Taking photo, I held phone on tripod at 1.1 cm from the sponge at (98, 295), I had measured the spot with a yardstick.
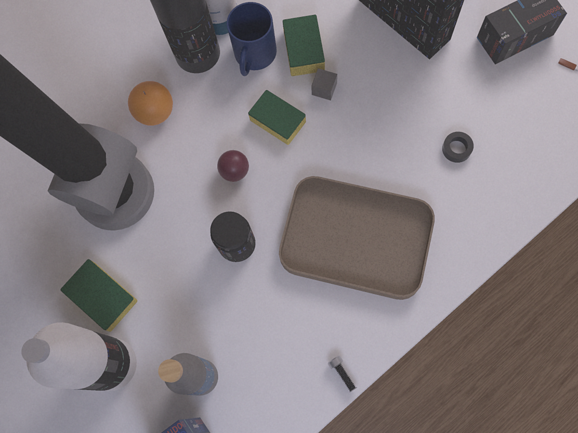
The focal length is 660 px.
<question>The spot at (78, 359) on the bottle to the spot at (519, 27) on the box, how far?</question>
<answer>0.918 m</answer>
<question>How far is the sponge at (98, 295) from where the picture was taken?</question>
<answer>1.1 cm can't be right. It looks like about 1.119 m.</answer>
